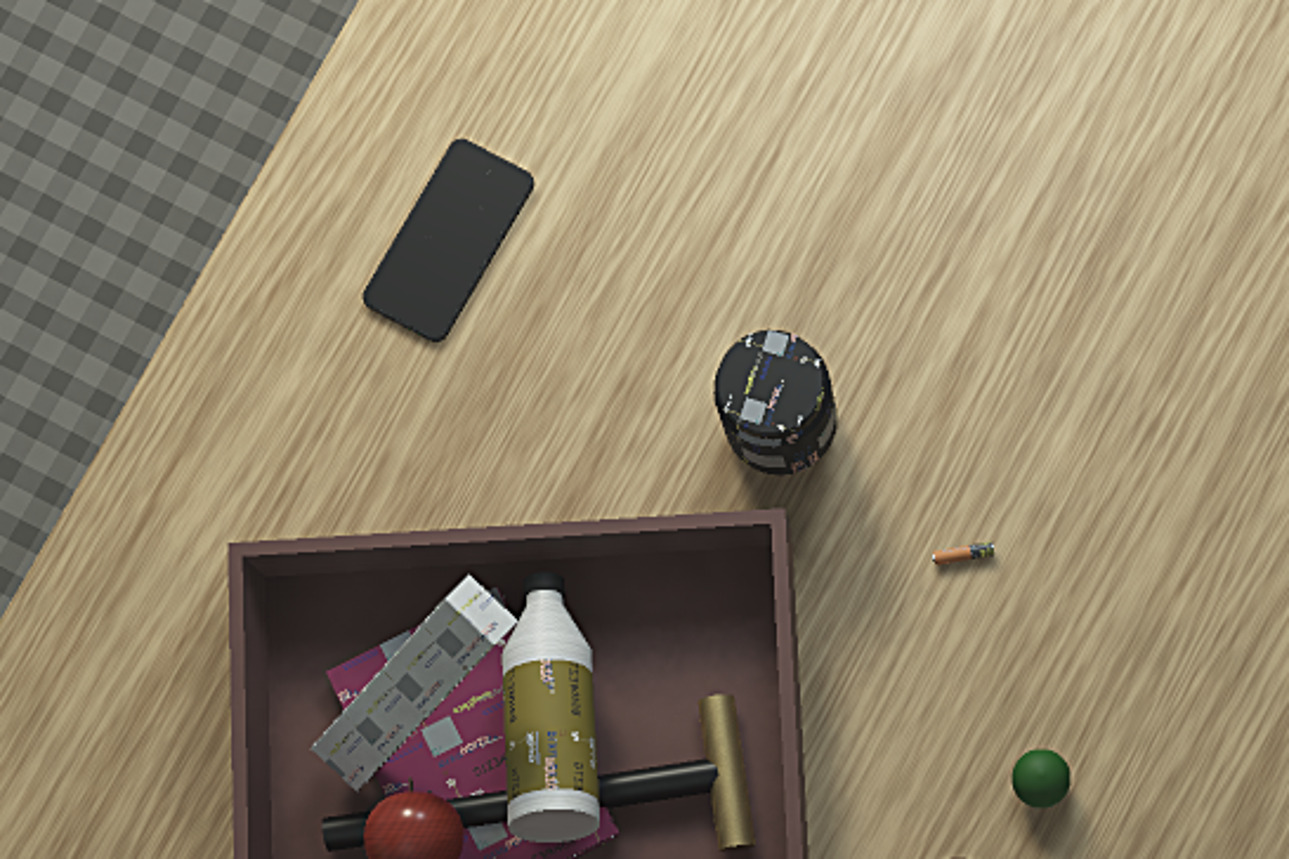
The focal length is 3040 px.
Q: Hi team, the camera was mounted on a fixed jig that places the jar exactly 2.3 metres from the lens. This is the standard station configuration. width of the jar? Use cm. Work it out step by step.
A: Depth = 230.0 cm (your figure)
Edge pixels: (721, 420), (830, 384)
Apparent size = sqrt((830 - 721)^2 + (420 - 384)^2) = 115 px
Physical size = depth * apparent size / focal length = 230.0 * 115 / 3040 = 8.7 cm
